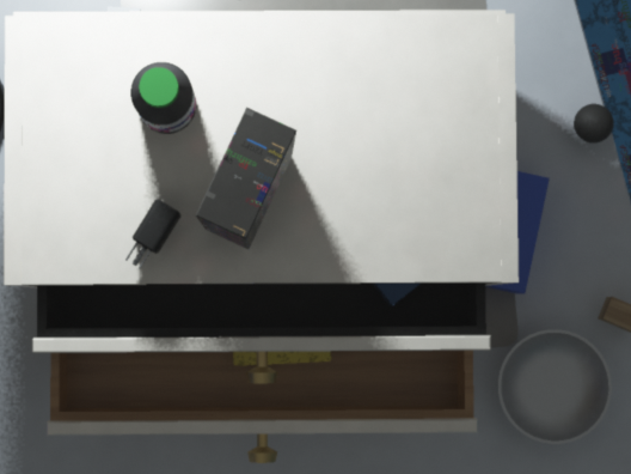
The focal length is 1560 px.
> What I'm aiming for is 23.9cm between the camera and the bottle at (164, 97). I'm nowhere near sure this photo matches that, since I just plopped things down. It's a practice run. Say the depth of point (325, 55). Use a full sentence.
Relative to the camera, point (325, 55) sits at a depth of 132.4cm.
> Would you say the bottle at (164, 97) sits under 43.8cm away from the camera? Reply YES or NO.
NO
